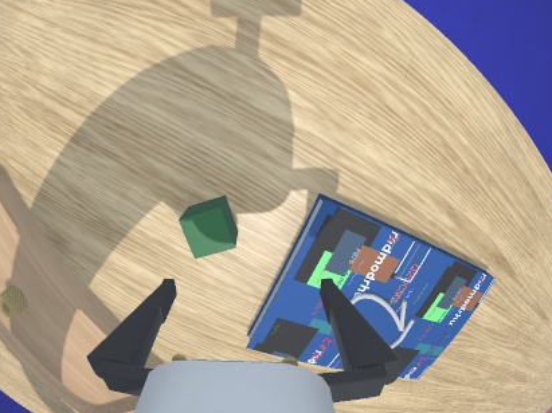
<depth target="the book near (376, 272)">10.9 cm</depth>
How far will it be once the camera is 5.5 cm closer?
5.4 cm
